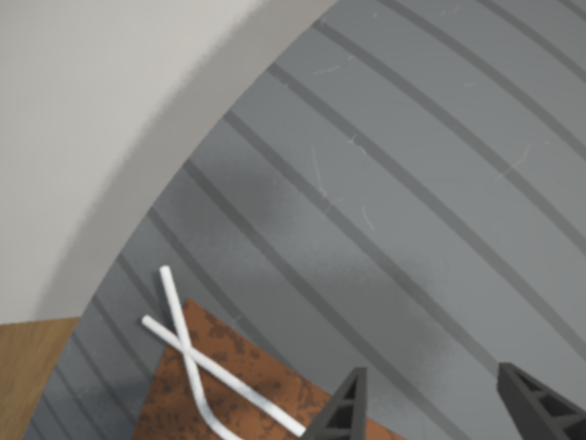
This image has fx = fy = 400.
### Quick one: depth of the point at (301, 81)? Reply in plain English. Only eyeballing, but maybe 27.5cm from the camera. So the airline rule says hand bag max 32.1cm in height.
The camera sees the point at (301, 81) at a depth of 20.2cm.

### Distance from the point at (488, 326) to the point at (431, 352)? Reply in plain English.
Measured in 3D, the distance from the point at (431, 352) to the point at (488, 326) is 2.8cm.

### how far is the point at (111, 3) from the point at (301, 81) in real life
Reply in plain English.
The 3D distance between the point at (301, 81) and the point at (111, 3) comes to 32.5cm.

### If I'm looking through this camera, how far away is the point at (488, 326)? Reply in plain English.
The camera depth at the point at (488, 326) is 15.5cm.

